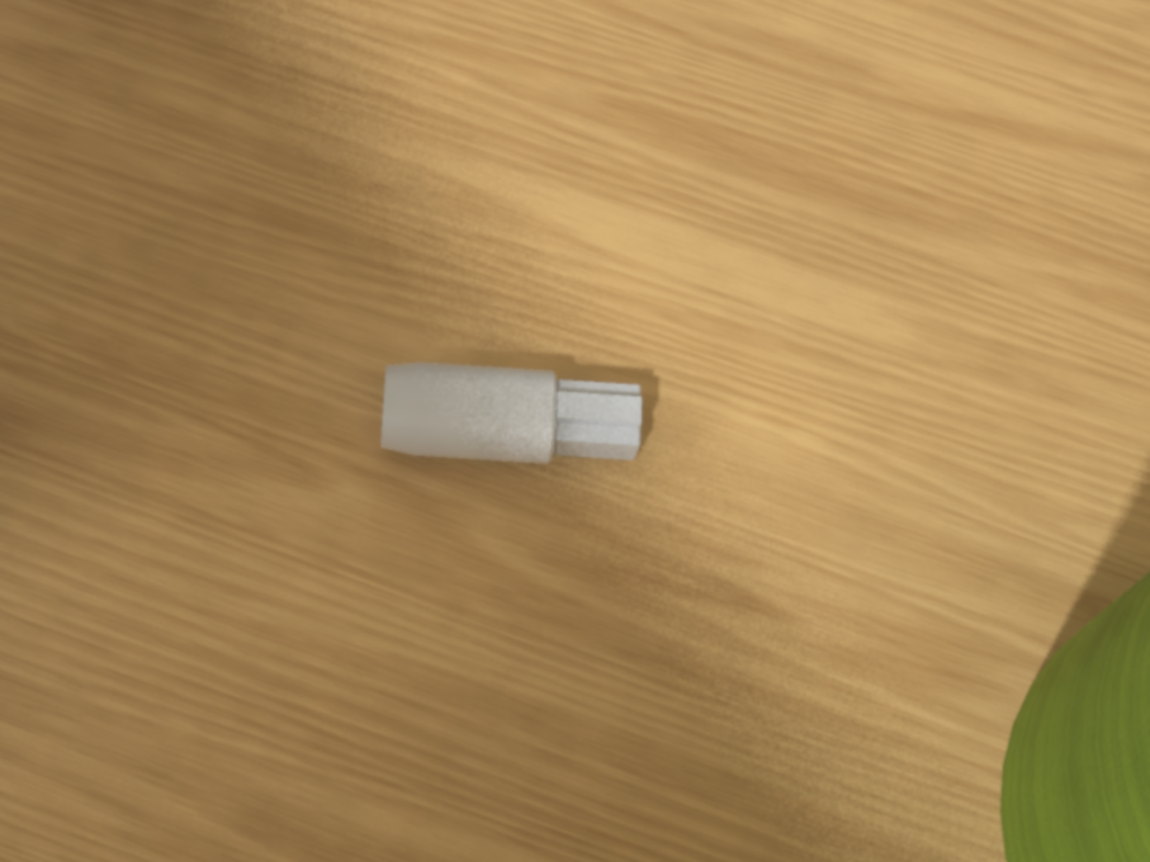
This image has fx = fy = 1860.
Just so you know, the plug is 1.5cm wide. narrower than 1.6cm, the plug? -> yes
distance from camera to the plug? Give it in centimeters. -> That's 30cm.
